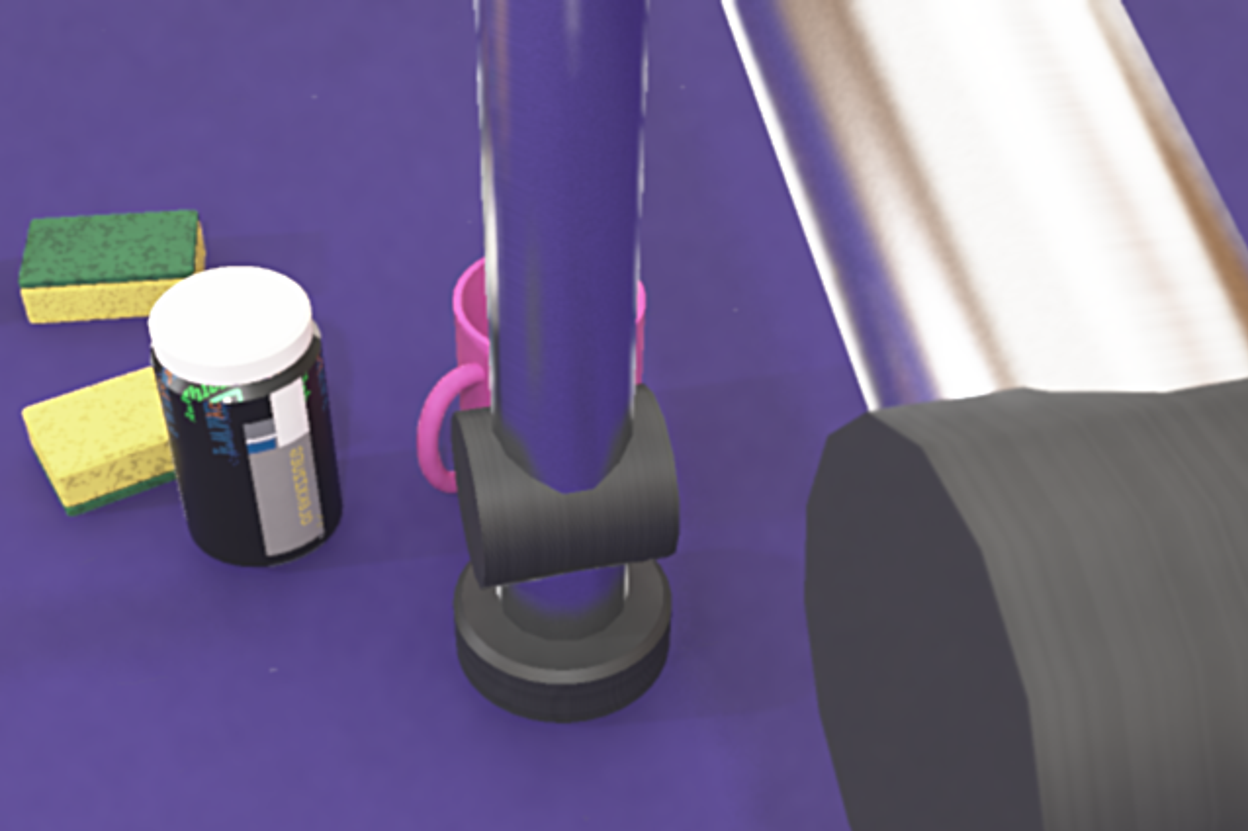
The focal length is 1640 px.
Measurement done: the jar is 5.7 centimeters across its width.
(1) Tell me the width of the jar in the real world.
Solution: 5.7 centimeters.
